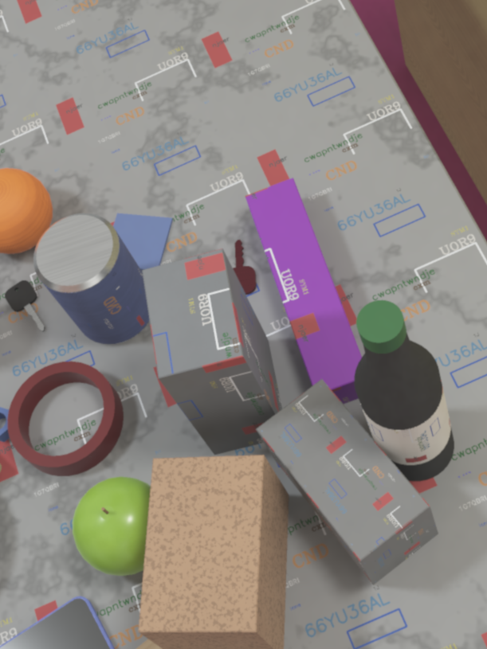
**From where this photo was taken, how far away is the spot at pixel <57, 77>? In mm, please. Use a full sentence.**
Relative to the camera, the spot at pixel <57, 77> sits at a depth of 1223 mm.

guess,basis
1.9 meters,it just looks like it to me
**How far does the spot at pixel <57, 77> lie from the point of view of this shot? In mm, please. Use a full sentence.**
Along the camera's viewing axis, the spot at pixel <57, 77> is 1223 mm out.

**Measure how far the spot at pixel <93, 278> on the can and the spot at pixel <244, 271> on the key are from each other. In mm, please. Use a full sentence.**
Between the spot at pixel <93, 278> on the can and the spot at pixel <244, 271> on the key, the distance is 154 mm.

